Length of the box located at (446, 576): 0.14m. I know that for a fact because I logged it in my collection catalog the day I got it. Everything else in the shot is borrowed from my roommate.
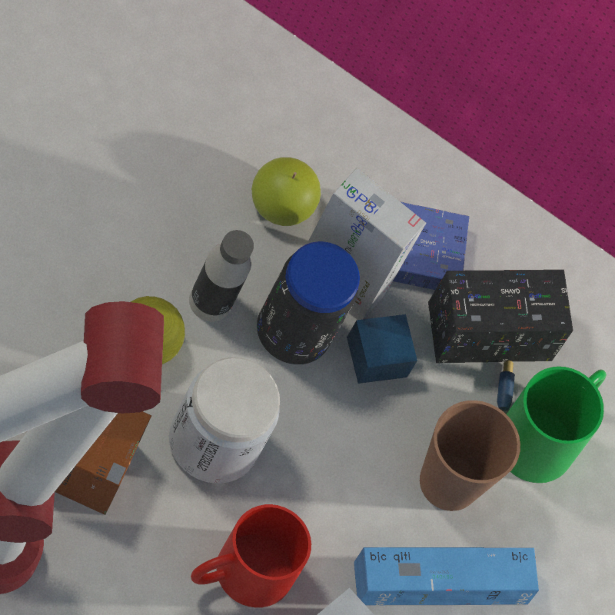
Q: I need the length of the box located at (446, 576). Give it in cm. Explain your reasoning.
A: Real size = 14.0 cm, as given
So the length is 14.0 cm.
